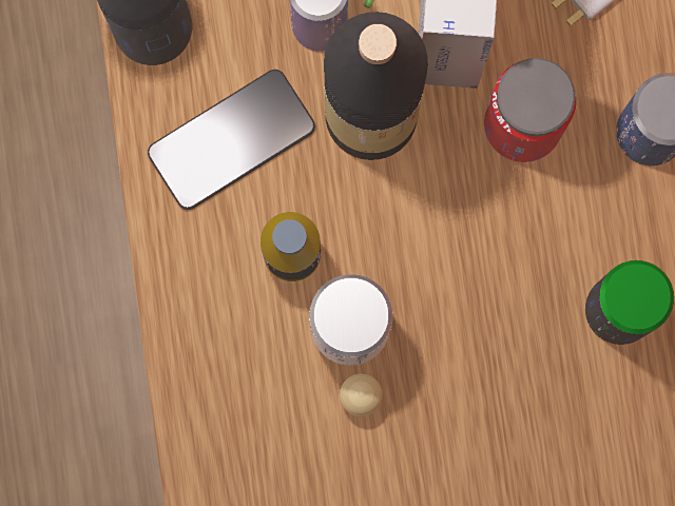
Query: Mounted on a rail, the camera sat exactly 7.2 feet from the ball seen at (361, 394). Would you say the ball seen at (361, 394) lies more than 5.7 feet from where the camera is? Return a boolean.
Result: True
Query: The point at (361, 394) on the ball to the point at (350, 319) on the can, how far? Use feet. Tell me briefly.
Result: I get 0.3 feet.
